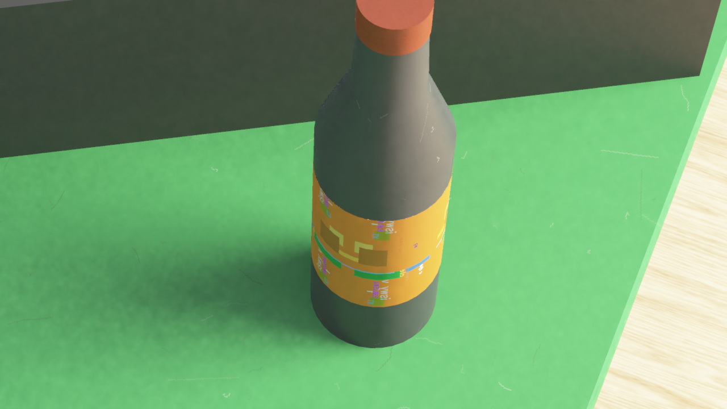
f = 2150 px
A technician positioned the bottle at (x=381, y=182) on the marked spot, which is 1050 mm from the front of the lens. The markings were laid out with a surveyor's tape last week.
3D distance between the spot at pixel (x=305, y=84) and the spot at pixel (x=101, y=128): 121 mm
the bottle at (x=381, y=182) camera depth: 1050 mm
